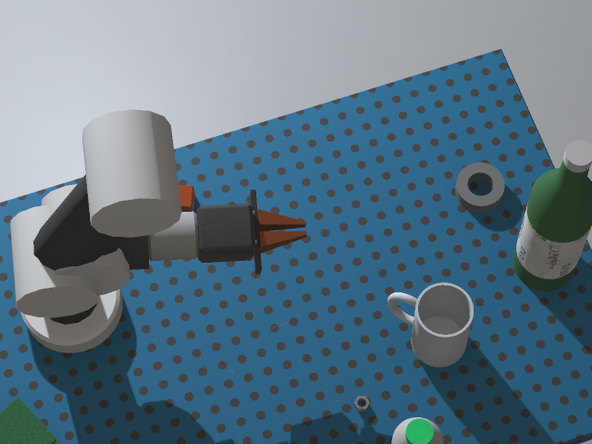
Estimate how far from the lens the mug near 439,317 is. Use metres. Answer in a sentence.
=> Measured from the camera, the mug near 439,317 is 1.85 m away.
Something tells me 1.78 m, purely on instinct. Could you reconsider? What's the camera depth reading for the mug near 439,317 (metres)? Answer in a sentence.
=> The mug near 439,317 sits 1.85 m from the camera.
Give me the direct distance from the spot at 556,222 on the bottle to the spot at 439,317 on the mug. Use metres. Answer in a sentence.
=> Taking depth into account, the spot at 556,222 on the bottle and the spot at 439,317 on the mug are 0.23 m apart.
